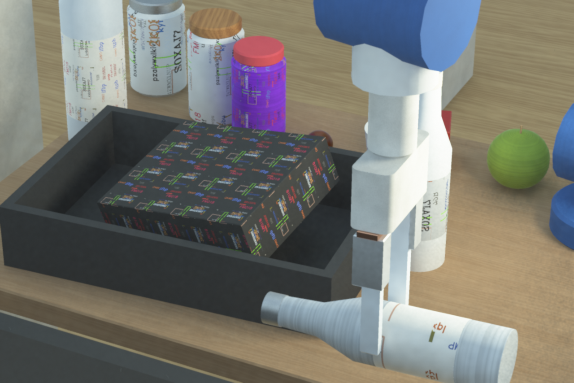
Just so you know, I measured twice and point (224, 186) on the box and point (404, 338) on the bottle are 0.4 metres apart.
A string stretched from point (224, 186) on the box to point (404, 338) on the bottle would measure 0.4 metres.
